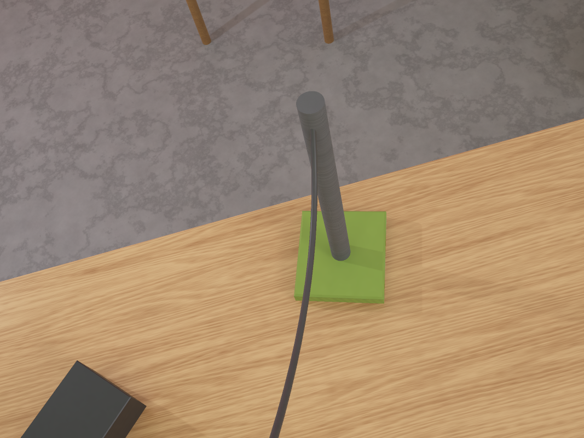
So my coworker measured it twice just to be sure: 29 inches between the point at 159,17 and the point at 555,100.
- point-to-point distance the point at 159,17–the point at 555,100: 29 inches
